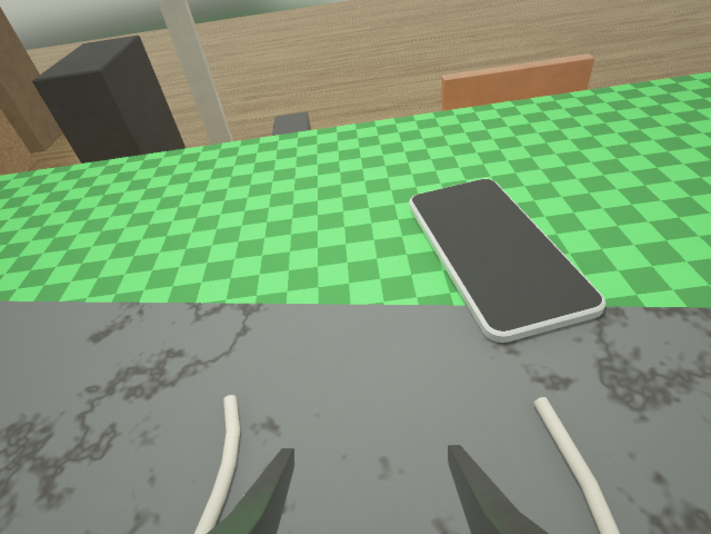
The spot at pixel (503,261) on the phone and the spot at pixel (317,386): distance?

0.131 m

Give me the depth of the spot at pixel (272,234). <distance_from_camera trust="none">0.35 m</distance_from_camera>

0.327 m

